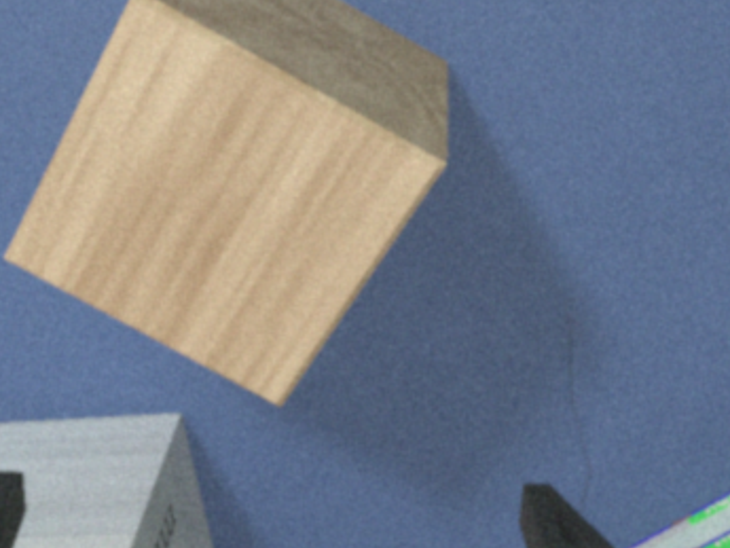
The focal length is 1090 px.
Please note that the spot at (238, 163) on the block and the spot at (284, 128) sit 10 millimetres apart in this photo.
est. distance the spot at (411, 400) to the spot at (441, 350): 16 millimetres
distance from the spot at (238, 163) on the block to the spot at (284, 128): 10 millimetres
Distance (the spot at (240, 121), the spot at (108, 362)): 110 millimetres
